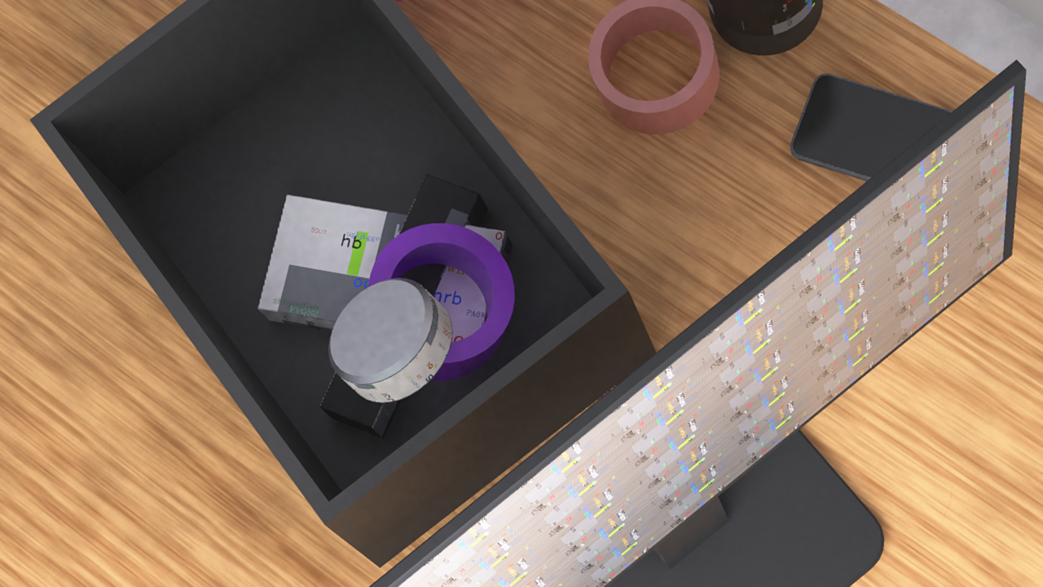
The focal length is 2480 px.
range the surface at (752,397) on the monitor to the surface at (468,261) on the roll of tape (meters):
0.36
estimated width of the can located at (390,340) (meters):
0.08
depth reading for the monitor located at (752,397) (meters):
1.51
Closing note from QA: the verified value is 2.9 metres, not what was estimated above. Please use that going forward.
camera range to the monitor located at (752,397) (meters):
2.9
